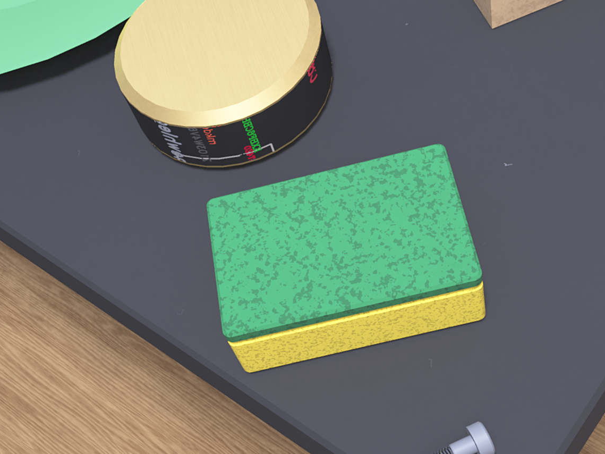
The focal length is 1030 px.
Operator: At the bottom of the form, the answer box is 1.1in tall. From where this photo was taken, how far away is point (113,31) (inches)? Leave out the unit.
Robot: 18.4
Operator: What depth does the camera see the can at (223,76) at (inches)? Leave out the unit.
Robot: 15.5
